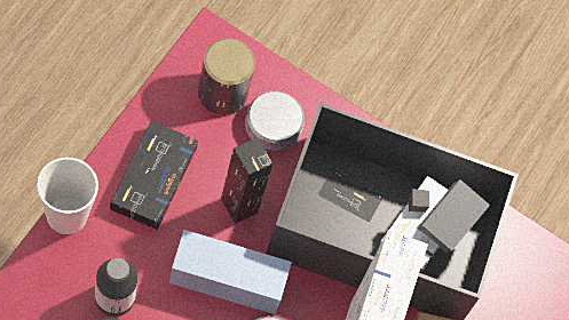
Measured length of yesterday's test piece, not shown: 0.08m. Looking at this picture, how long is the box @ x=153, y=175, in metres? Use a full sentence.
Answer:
The span of the box @ x=153, y=175 along its longest direction is 0.15m.
